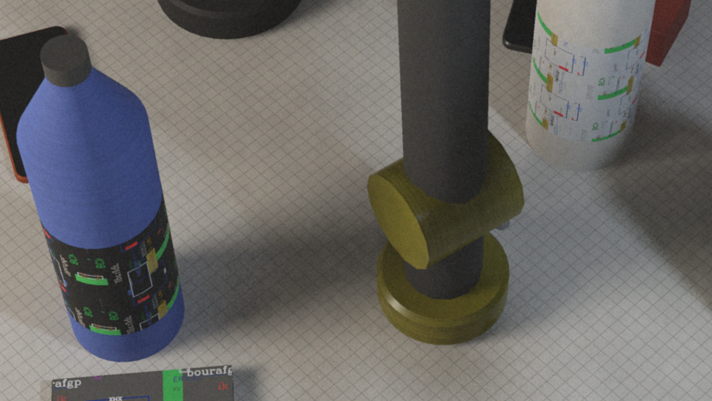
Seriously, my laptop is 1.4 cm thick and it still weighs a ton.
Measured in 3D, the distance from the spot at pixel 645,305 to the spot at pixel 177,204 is 38.1 cm.
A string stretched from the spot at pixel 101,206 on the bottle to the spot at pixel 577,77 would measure 38.7 cm.
